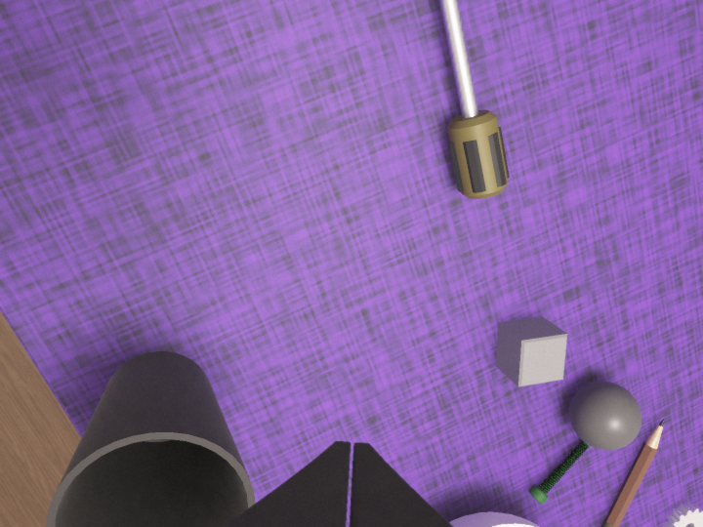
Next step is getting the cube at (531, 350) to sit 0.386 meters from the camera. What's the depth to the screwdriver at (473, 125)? 0.309 meters
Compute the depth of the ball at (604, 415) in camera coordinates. 0.376 meters
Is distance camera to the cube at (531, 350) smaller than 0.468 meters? yes
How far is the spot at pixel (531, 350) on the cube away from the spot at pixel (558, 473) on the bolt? 0.117 meters
